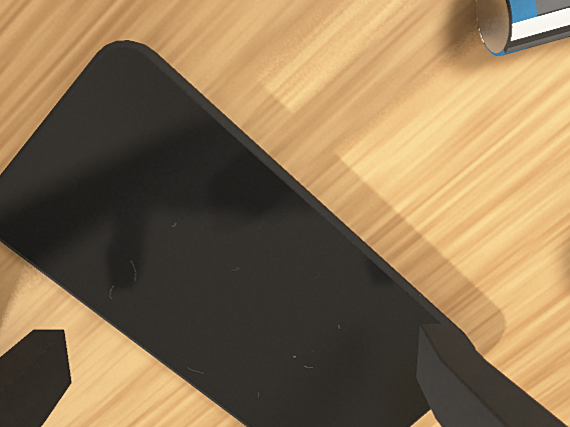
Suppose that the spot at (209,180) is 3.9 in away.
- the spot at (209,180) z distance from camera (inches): 3.9
